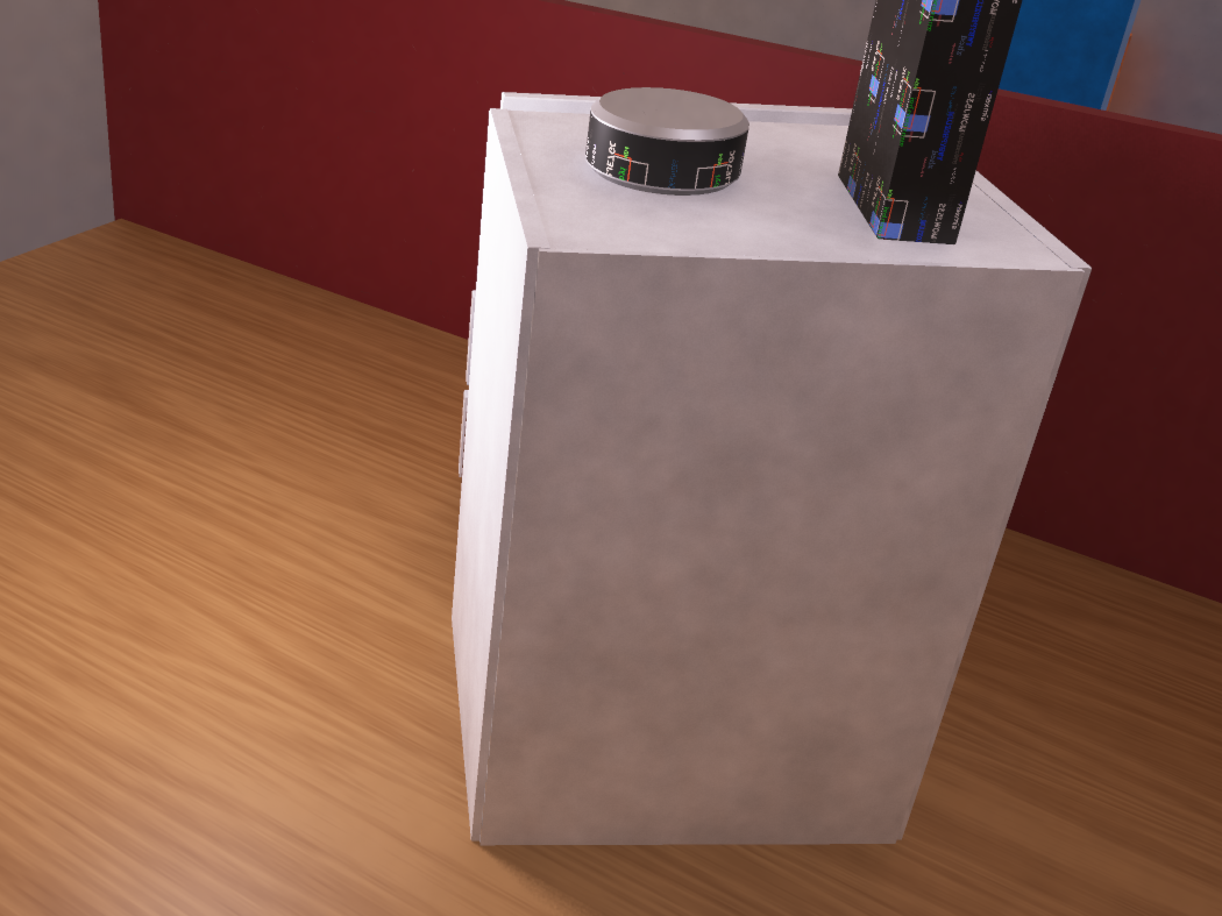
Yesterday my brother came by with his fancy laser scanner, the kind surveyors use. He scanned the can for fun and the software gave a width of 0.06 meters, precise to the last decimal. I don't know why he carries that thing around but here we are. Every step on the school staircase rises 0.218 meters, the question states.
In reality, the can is 0.06 meters wide.
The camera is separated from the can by 0.492 meters.
